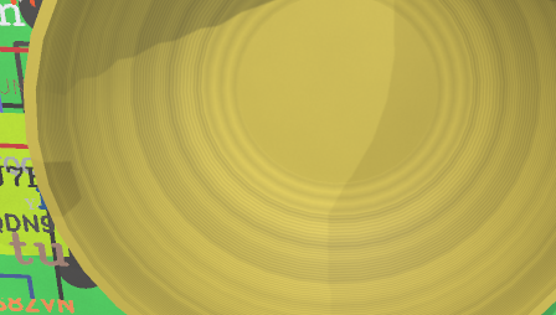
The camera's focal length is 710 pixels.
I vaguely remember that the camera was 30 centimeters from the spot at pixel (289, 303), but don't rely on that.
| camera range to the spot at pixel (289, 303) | 23.4 centimeters. |
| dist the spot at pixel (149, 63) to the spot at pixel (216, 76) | 2.2 centimeters. |
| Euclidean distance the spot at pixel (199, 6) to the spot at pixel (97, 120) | 4.5 centimeters. |
